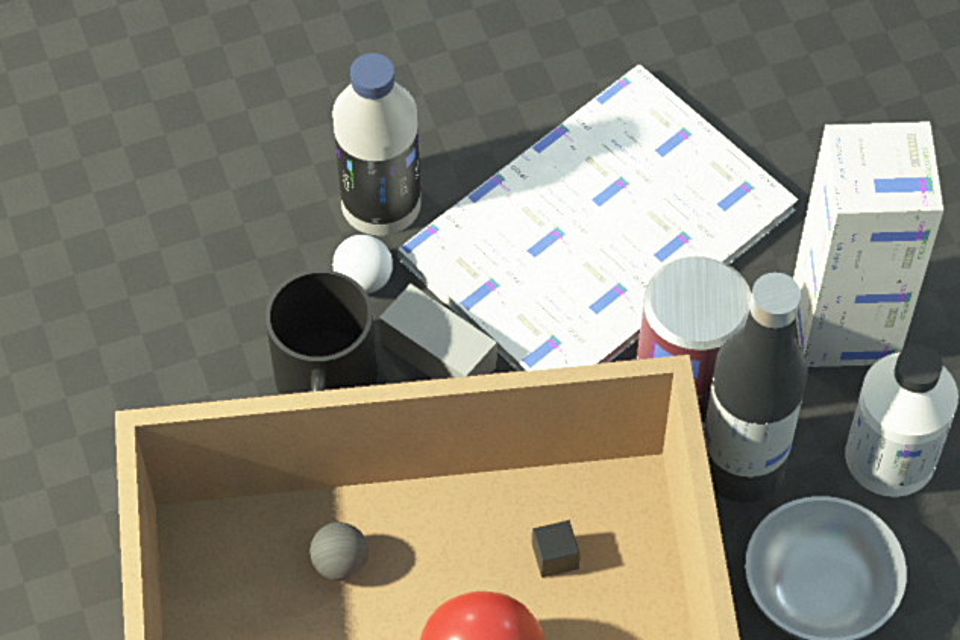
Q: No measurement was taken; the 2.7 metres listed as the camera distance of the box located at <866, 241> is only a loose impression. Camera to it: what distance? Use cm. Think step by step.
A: Actual size ~ 8.8 cm
Edge pixels: (805, 231), (928, 257)
Size in pixels = sqrt((928 - 805)**2 + (257 - 231)**2) = 126 px
Focal length ~ 2430 px
Distance from the camera = focal length * actual size / size in pixels = 2430 * 8.8 / 126 = 169.7 cm
